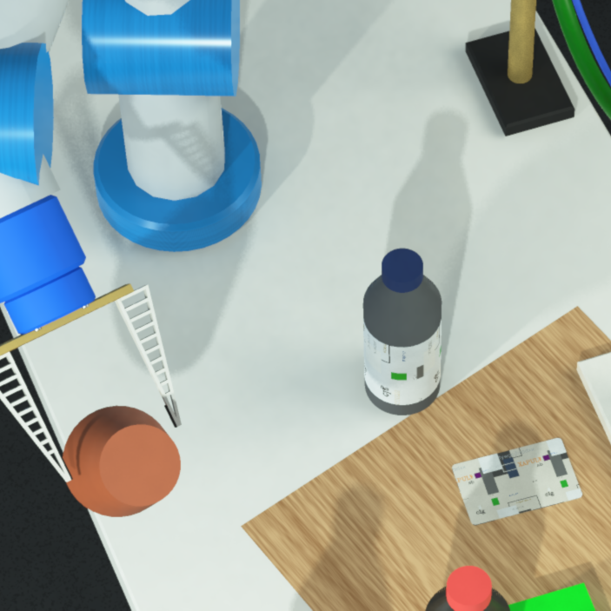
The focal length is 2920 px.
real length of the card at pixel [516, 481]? around 0.3 ft
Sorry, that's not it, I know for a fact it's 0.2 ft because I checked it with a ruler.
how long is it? 0.2 ft
